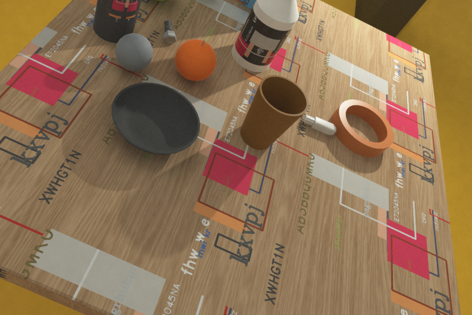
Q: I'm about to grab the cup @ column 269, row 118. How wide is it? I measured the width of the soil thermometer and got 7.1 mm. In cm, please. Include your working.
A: Distance from the camera ≈ 57.0 cm
Opposite edges: (254, 96), (286, 129)
Apparent span = √((286 - 254)² + (129 - 96)²) = 46 px
Focal length ≈ 440 px
True span = distance from the camera · apparent span / focal length = 57.0 · 46 / 440 = 6.0 cm
